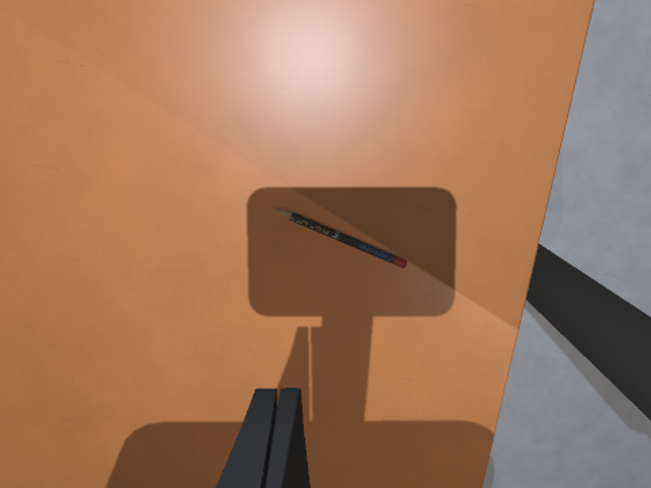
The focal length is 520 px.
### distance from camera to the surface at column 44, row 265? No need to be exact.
About 17 inches.

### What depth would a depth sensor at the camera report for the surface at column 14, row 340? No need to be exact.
About 17 inches.

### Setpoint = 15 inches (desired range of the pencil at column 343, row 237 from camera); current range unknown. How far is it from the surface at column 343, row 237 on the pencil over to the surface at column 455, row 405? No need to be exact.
About 7 inches.

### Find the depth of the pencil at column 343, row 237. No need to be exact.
About 16 inches.

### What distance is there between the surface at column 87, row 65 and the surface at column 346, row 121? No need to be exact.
About 8 inches.

